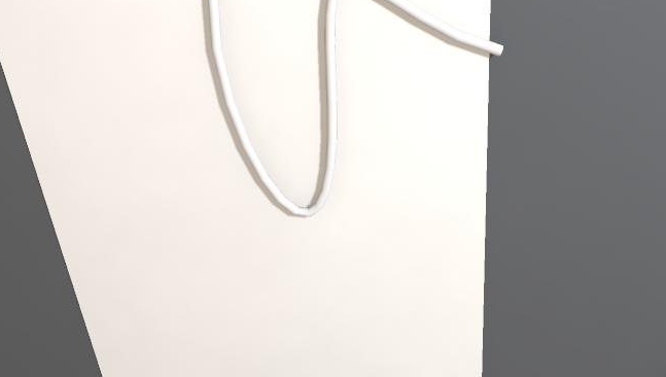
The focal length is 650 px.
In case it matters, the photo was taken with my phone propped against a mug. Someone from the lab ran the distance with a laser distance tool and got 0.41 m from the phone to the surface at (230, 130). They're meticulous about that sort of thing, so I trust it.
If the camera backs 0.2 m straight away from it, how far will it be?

That would be 0.61 m.

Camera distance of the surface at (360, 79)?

That's 0.388 m.

